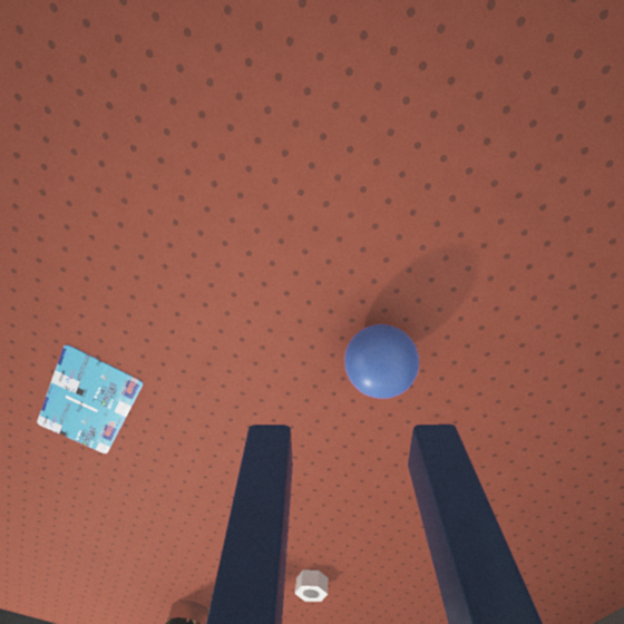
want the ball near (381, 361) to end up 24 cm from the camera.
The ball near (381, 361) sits 18.5 cm from the camera.
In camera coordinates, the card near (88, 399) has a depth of 26.2 cm.
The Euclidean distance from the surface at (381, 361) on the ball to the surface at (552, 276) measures 10 cm.
